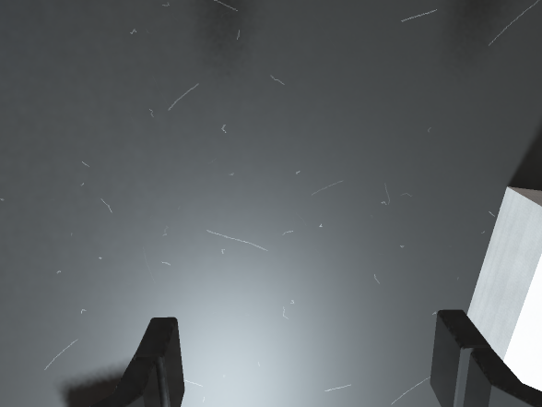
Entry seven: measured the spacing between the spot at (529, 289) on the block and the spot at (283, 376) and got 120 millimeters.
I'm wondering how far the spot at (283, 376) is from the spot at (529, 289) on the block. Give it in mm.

120

